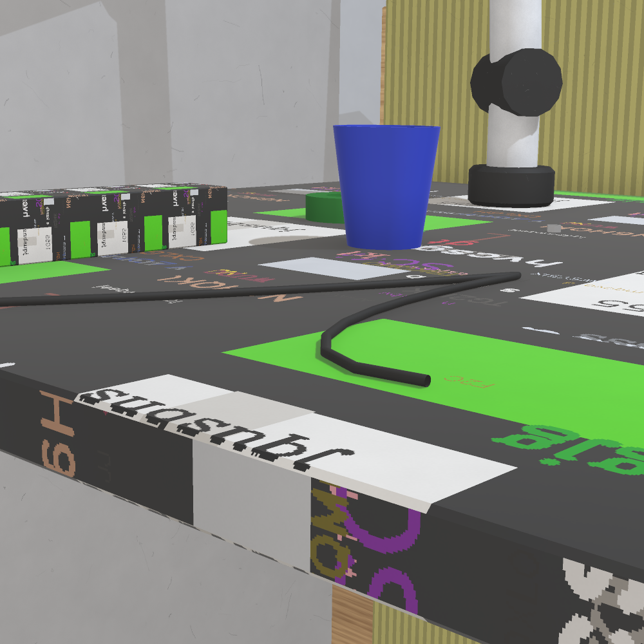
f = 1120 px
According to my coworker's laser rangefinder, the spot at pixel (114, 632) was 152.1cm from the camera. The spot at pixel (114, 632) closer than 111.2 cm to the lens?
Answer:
No.
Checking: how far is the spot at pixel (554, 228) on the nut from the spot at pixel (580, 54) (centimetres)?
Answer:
I get 51.8 cm.
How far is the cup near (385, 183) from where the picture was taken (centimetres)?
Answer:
That's 83.4 cm.
